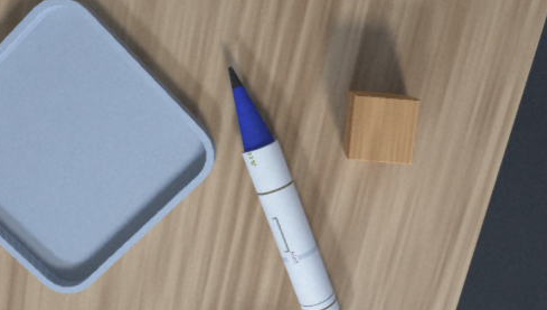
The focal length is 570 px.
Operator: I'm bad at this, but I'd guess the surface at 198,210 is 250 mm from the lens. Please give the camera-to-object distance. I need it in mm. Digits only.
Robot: 284
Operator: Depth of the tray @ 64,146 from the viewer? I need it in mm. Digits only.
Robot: 277
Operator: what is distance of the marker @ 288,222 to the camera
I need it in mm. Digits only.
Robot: 264
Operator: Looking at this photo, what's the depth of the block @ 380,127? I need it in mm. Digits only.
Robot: 245
